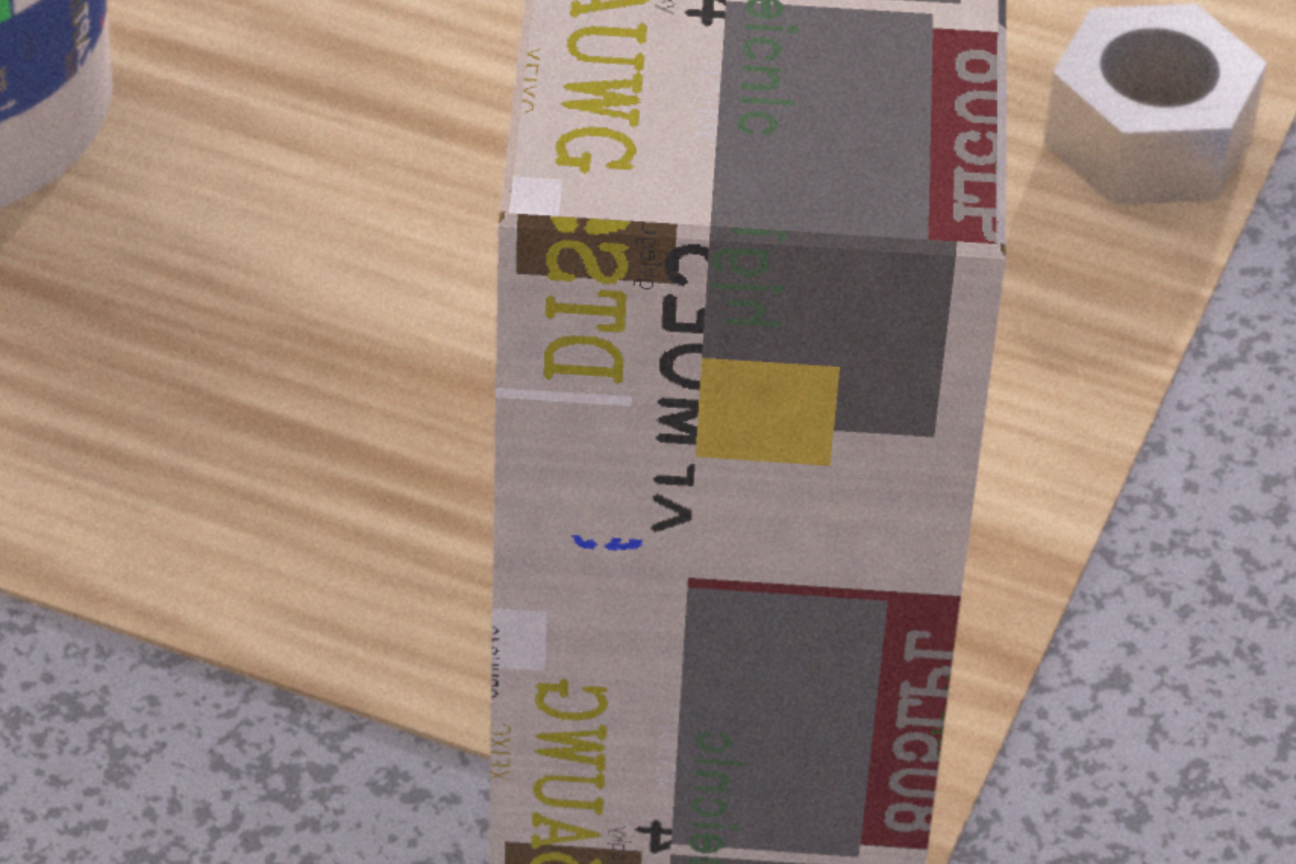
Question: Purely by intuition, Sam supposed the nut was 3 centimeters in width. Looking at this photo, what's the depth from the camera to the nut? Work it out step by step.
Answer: True size ≈ 2.8 cm
Edge pixels: (1050, 90), (1256, 118)
Size in pixels = √((1256 - 1050)² + (118 - 90)²) = 208 px
Focal length ≈ 4410 px
Depth = focal length · true size / size in pixels = 4410 · 2.8 / 208 = 59.4 cm
